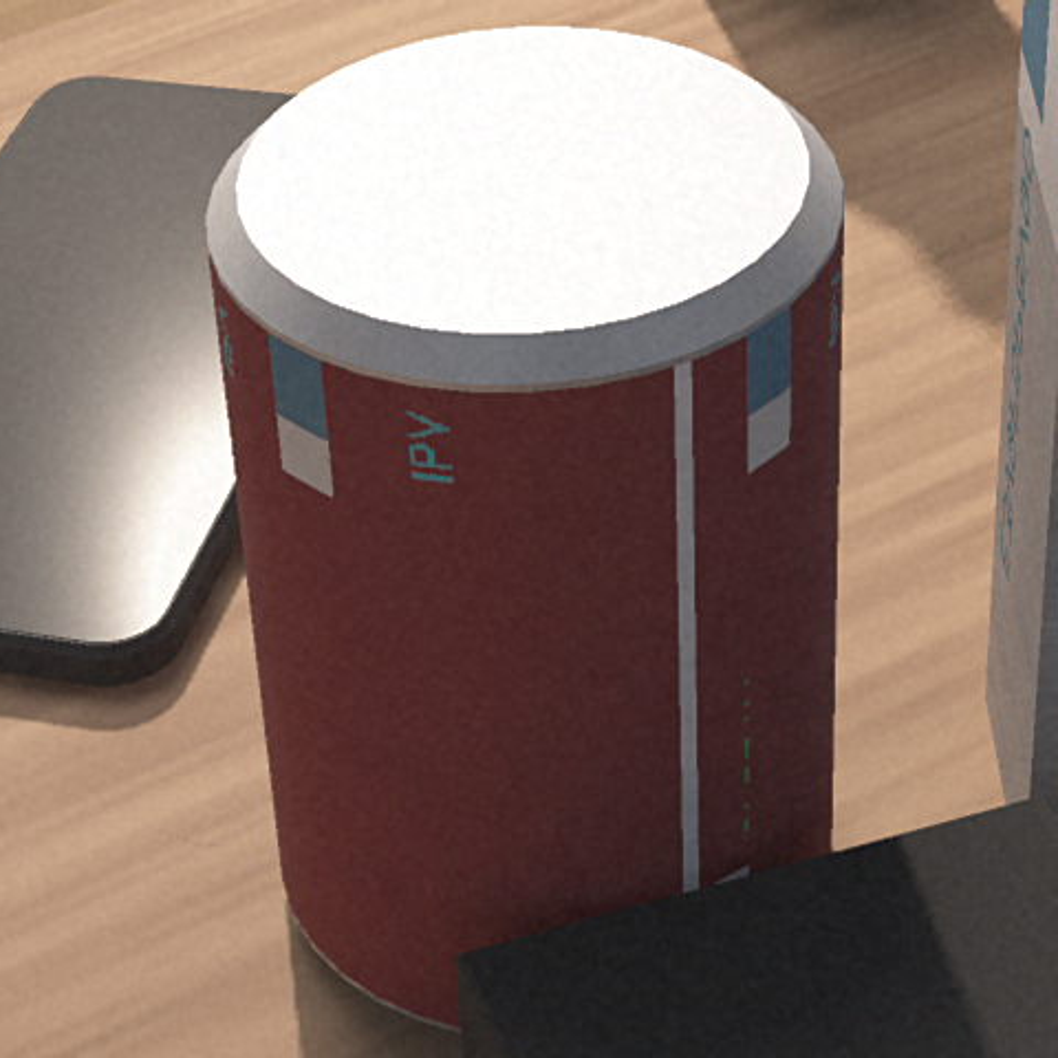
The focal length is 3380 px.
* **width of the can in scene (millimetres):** 72
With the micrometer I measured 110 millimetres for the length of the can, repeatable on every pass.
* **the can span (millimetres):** 110
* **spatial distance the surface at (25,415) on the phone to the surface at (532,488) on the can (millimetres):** 181
